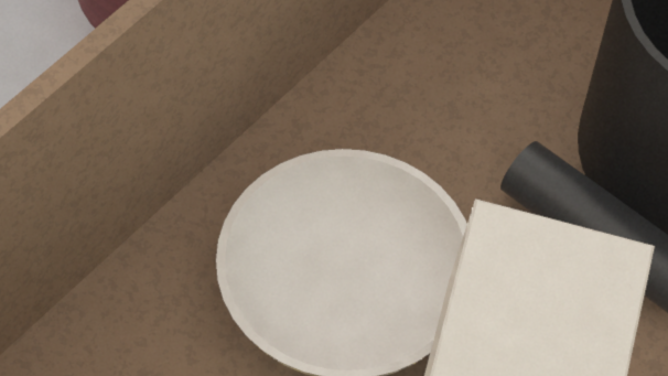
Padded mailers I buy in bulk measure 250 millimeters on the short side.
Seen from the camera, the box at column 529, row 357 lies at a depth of 501 millimeters.
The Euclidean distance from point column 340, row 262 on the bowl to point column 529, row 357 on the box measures 133 millimeters.
